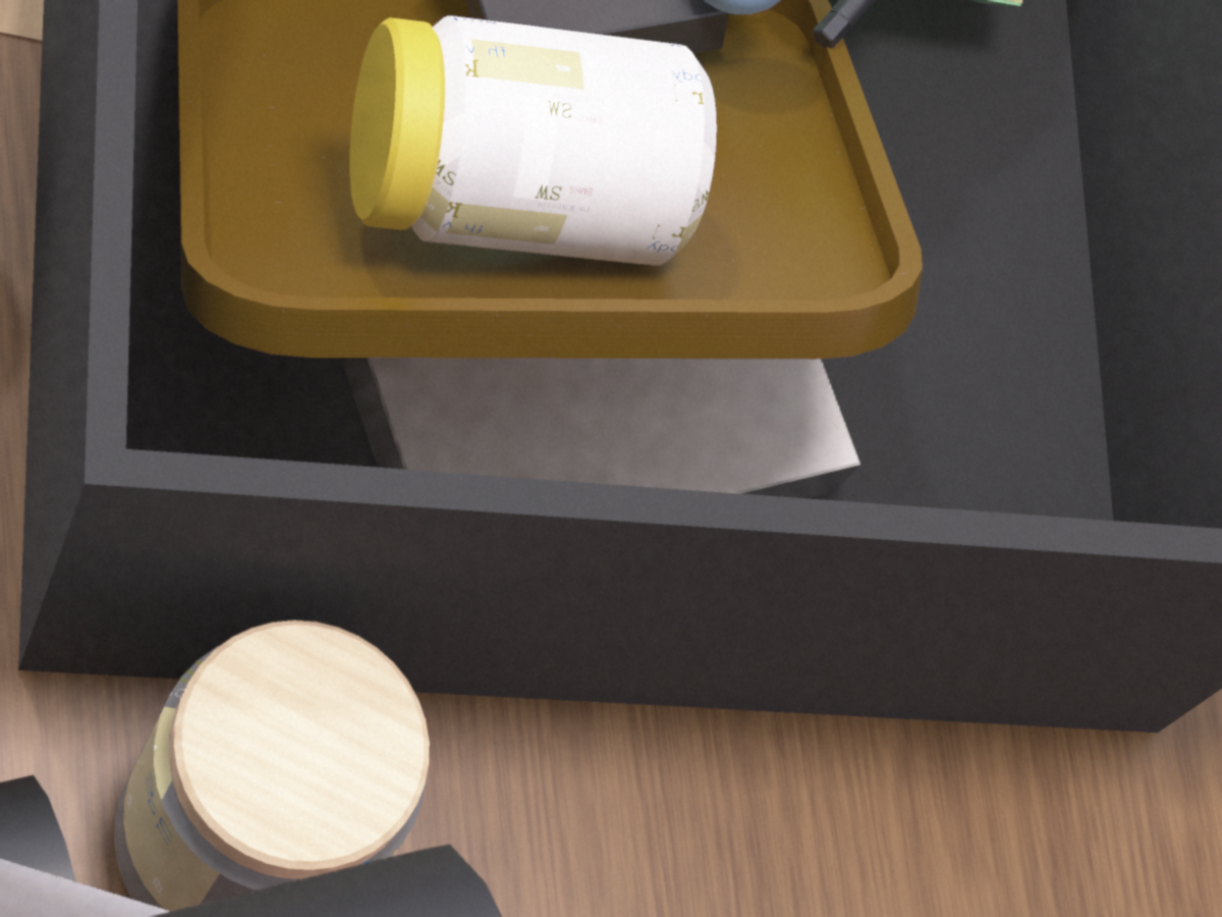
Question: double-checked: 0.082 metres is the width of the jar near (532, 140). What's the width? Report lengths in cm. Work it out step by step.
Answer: Actual size ≈ 8.2 cm (given)
So the width is 8.2 cm.
